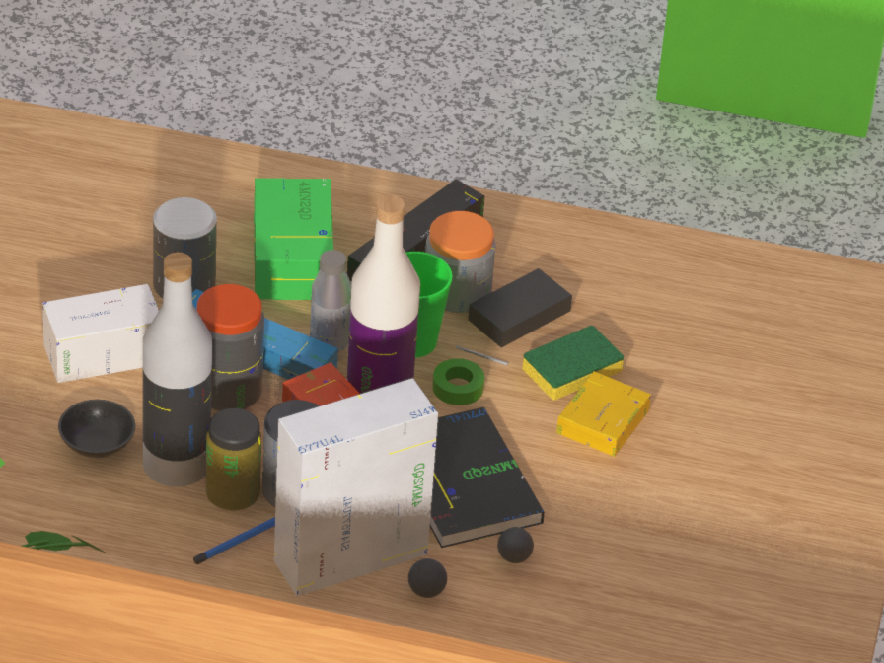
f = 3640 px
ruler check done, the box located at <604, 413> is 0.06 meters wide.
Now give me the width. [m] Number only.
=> 0.06
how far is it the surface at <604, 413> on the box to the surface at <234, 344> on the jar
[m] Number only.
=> 0.32
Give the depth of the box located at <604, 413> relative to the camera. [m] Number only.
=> 3.12
